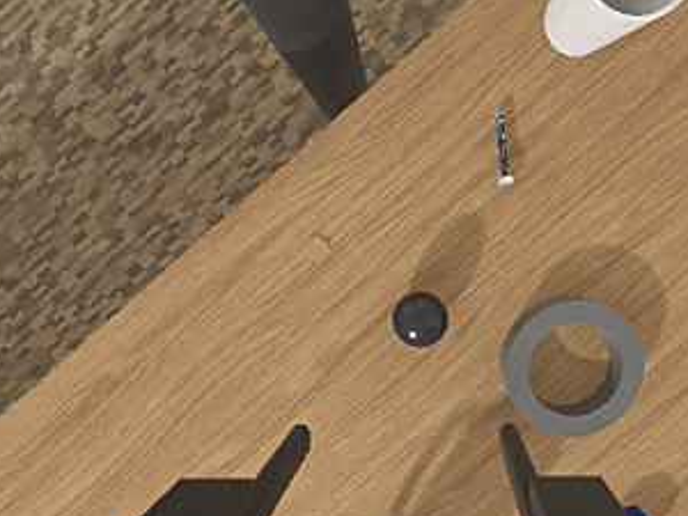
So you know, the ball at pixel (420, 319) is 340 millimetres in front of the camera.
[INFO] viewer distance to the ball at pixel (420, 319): 340 millimetres.
